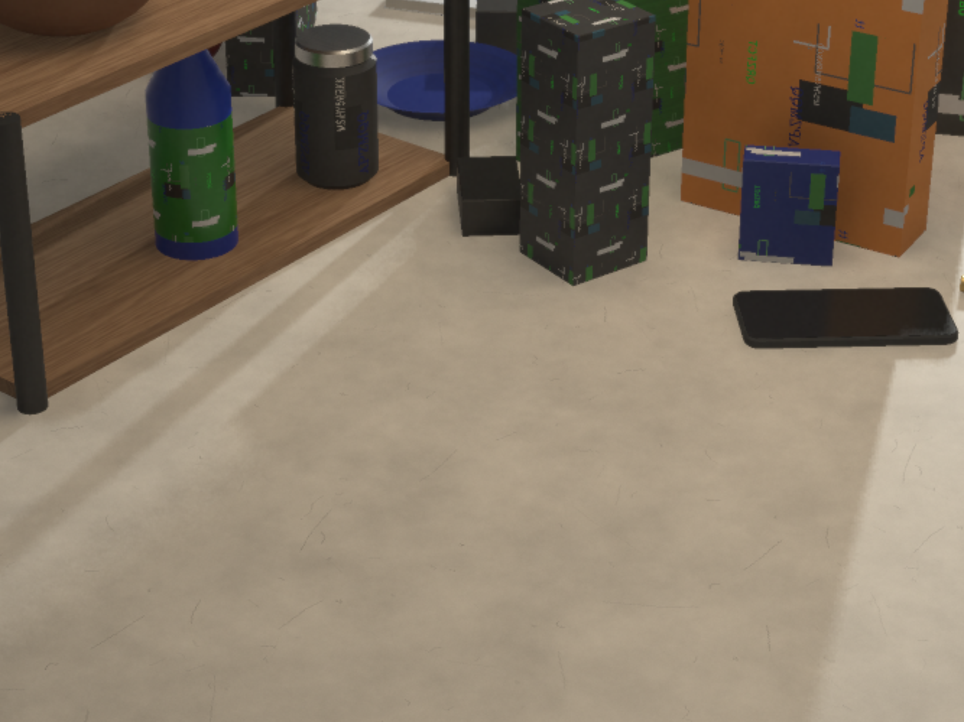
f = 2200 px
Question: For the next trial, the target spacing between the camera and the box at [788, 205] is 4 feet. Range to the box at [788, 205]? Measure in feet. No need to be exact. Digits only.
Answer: 5

